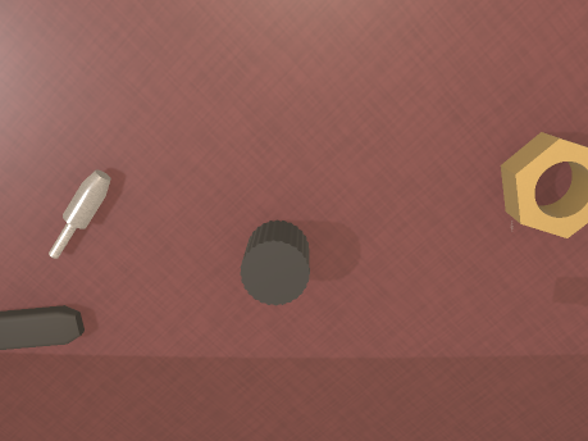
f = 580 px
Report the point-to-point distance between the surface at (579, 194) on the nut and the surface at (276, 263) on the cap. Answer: Approximately 0.115 m
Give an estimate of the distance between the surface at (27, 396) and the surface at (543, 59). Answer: Approximately 0.251 m
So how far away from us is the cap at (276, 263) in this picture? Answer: Approximately 0.205 m
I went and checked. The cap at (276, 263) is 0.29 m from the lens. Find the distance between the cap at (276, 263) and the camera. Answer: 0.29 m
